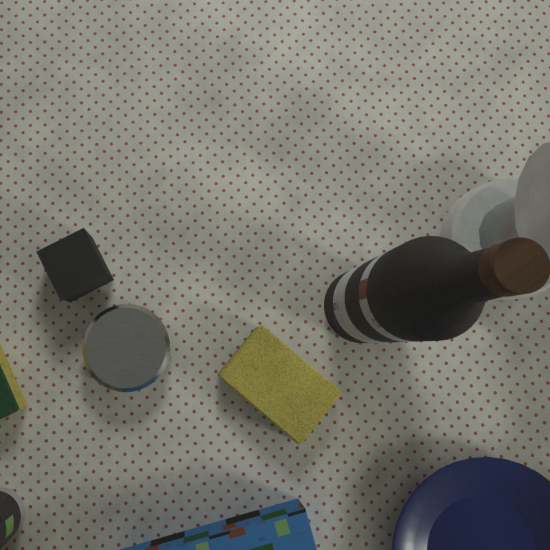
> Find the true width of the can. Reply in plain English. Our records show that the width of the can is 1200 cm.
It looks closer to 8.4 cm, so I'd double-check that 1200 cm.
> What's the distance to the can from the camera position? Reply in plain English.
56.8 cm, roughly.
